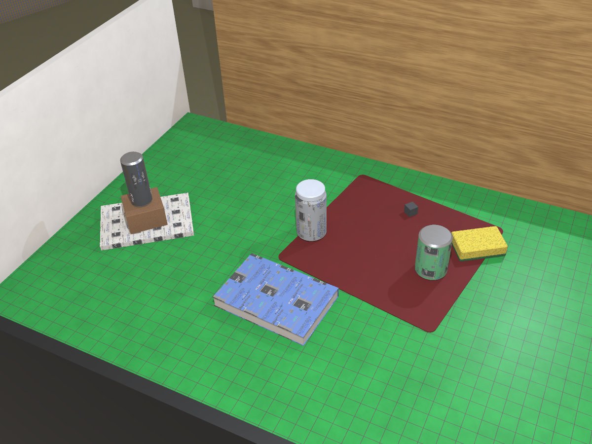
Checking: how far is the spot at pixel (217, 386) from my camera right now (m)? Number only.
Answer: 1.32
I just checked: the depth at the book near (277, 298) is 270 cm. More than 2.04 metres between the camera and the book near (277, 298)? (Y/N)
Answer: Y
